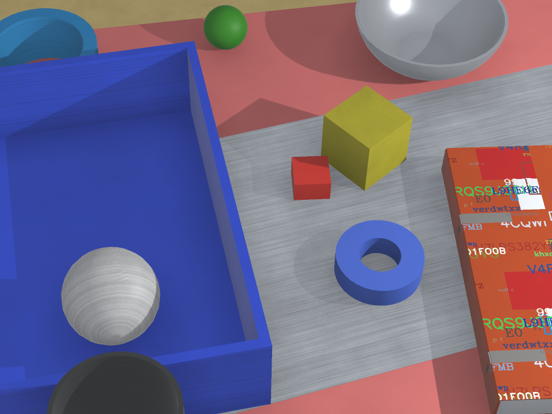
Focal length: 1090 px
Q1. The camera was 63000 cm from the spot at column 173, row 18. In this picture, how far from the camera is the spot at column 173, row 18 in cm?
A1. 63000 cm can't be right. It looks like about 235 cm.

